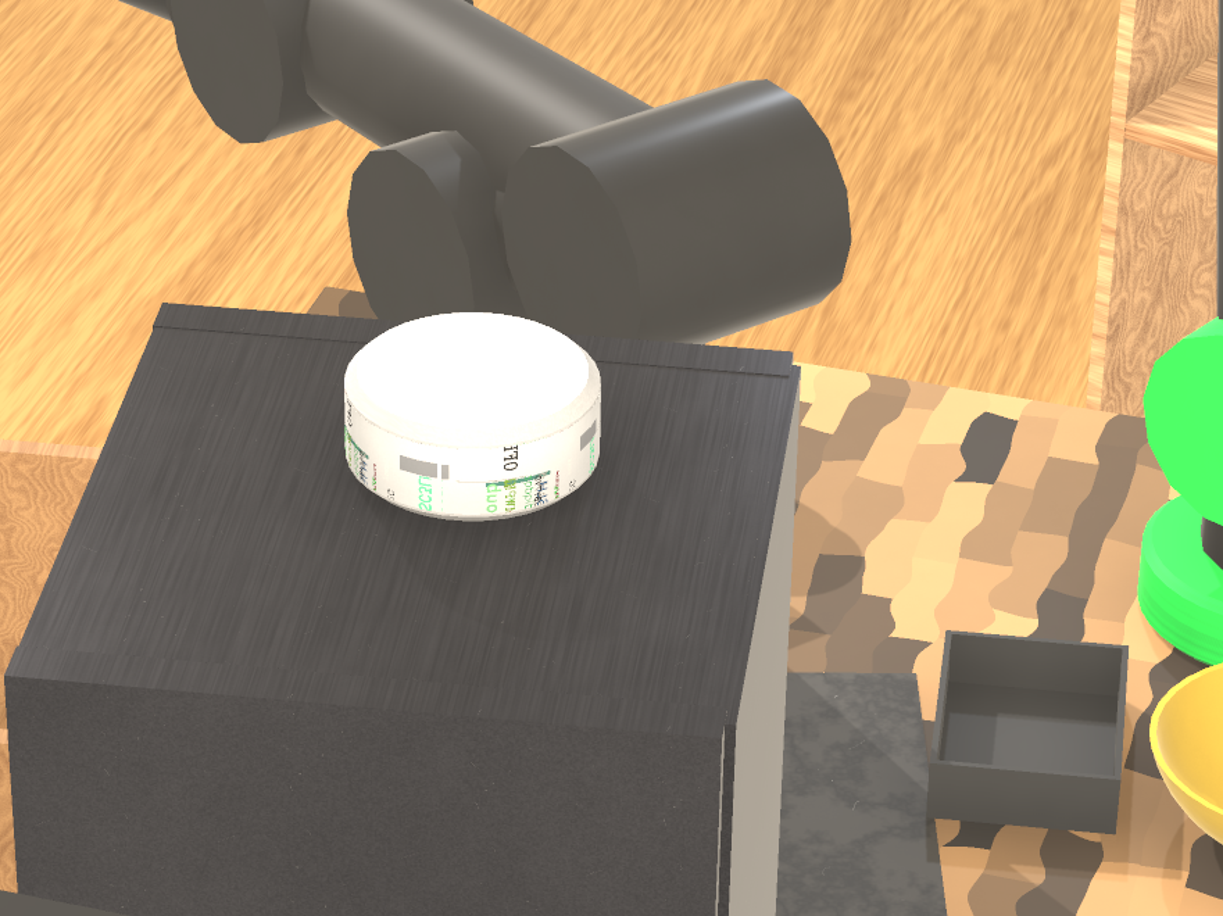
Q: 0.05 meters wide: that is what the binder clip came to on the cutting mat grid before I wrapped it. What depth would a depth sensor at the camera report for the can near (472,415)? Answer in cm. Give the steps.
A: Physical size: about 8.4 cm
Edges: (344, 416), (600, 416)
Size in the image = 600 - 344 = 256 px
Focal length: about 4590 px
Distance from the camera = focal length * physical size / size in the image = 4590 * 8.4 / 256 = 150.6 cm
